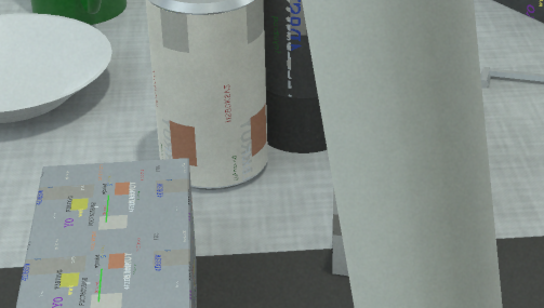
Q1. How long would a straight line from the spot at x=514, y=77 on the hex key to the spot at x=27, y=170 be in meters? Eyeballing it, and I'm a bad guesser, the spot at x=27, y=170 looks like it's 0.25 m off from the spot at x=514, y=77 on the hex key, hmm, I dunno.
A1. 0.335

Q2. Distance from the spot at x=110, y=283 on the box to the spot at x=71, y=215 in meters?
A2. 0.058

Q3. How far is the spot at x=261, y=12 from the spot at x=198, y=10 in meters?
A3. 0.042

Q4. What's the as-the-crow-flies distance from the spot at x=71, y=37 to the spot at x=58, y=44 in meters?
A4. 0.011

